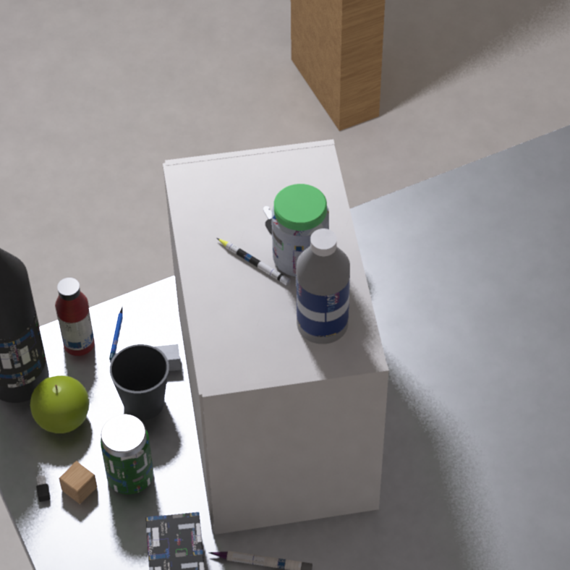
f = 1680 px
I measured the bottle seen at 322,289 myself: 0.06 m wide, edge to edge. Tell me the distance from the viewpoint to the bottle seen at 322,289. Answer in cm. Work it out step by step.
Actual size = 6.0 cm (as stated)
Edges: (296, 286), (349, 286)
Size in pixels = 349 - 296 = 53 px
Depth = focal length · actual size / size in pixels = 1680 · 6.0 / 53 = 190.2 cm
